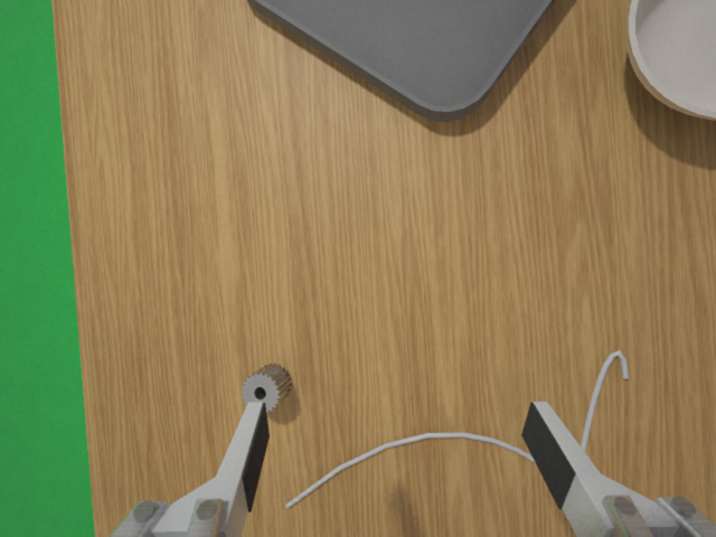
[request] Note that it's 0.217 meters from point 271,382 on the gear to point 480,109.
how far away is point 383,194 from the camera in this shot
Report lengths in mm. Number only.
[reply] 237
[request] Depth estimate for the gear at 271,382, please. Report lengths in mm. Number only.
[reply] 231
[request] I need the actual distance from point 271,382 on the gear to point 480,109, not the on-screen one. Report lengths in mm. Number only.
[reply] 217
